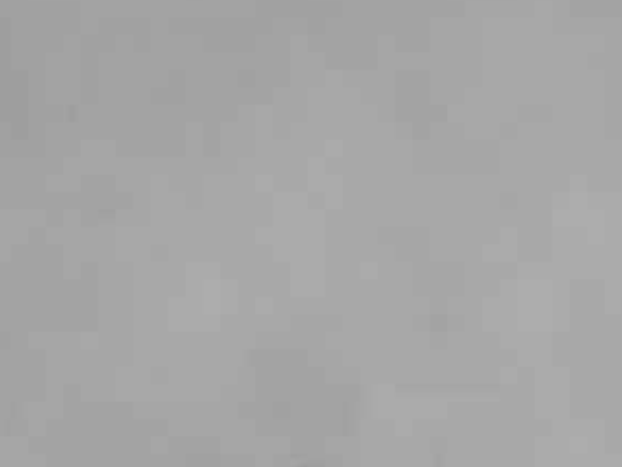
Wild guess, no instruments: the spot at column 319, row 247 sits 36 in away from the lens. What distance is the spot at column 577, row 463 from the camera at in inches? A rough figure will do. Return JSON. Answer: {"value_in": 13}
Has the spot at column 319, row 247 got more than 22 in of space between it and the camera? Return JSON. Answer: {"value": false}
